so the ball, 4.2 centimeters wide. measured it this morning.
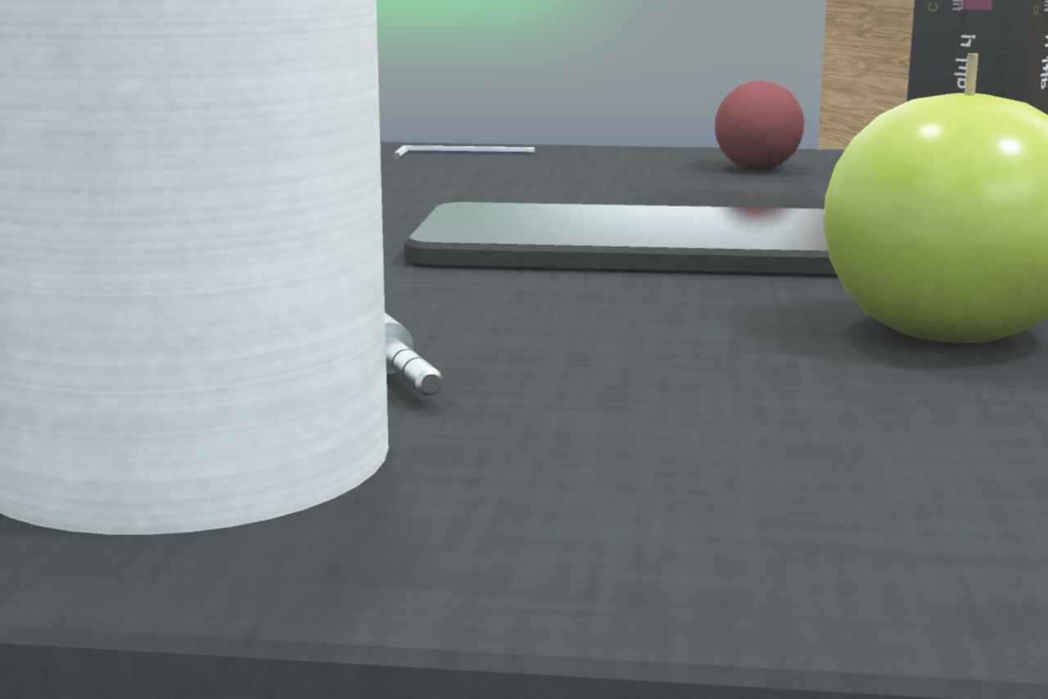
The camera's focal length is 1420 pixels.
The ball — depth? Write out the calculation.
Real span ≈ 4.2 cm (from the question)
Endpoints: (715, 125), (803, 125)
Apparent span = 803 − 715 = 88 px
Depth = focal length × real span ÷ apparent span = 1420 × 4.2 ÷ 88 = 67.8 cm
